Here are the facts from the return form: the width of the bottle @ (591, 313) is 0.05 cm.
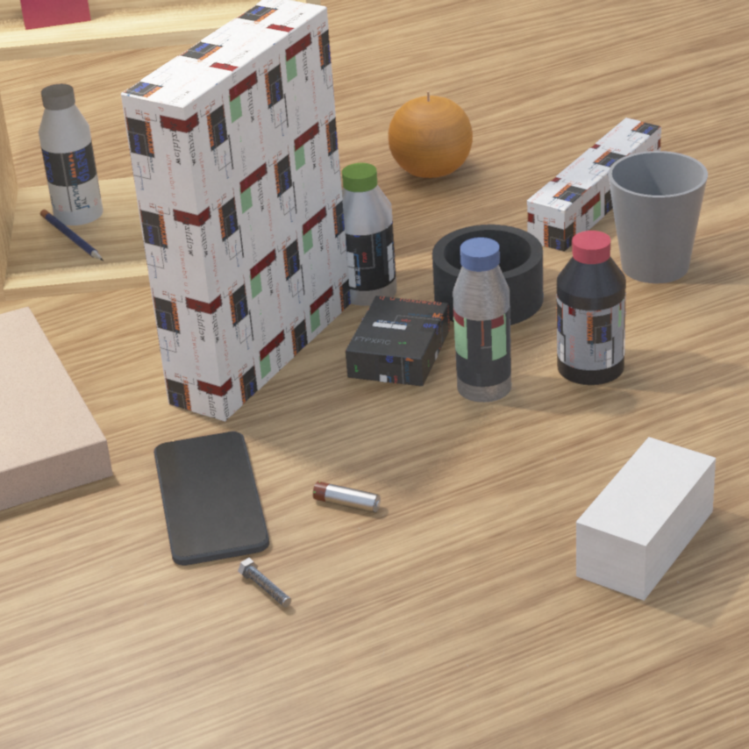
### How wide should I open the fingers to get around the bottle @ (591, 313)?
I think there's been a mix-up: it looks like 0.05 m, not 0.05 cm.

